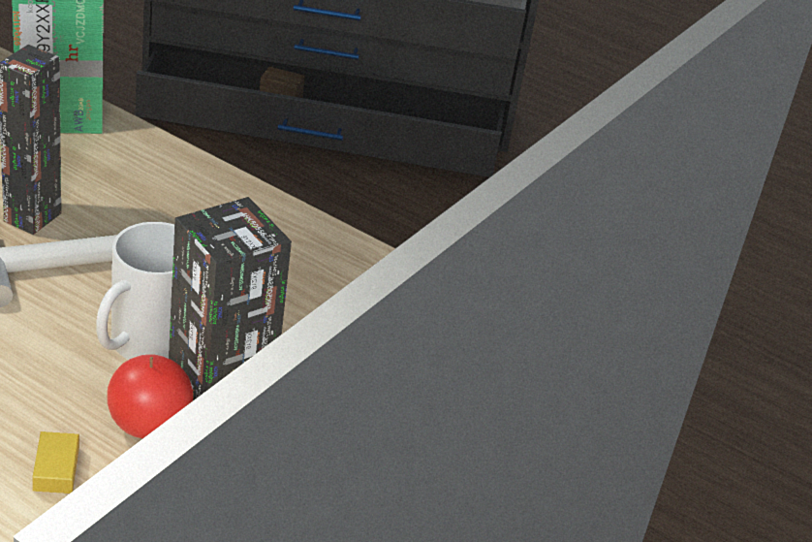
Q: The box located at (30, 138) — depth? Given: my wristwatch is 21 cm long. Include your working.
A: Real span ≈ 19.0 cm
Edge pixels: (28, 45), (30, 233)
Span in pixels = √((30 - 28)² + (233 - 45)²) = 188 px
Focal length ≈ 1600 px
Distance from the camera = focal length × real span / span in pixels = 1600 × 19.0 / 188 = 161.7 cm
